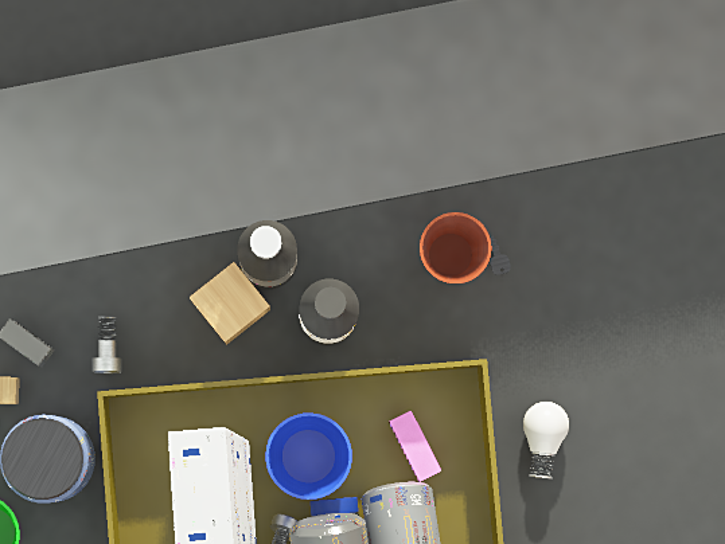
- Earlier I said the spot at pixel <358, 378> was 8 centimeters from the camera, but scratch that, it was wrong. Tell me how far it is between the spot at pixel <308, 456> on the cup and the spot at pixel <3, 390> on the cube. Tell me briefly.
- Somewhere around 33 centimeters.
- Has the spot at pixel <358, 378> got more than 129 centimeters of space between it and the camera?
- yes
